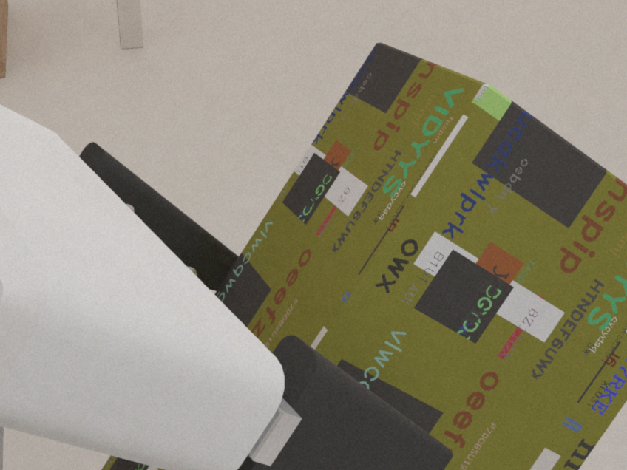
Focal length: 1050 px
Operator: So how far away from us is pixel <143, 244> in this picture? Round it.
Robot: 22cm.
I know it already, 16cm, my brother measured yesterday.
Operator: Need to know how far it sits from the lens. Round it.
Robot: 16cm.
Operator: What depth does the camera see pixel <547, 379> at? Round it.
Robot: 21cm.
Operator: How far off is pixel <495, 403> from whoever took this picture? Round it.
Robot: 21cm.
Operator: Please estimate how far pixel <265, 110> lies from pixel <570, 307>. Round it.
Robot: 179cm.
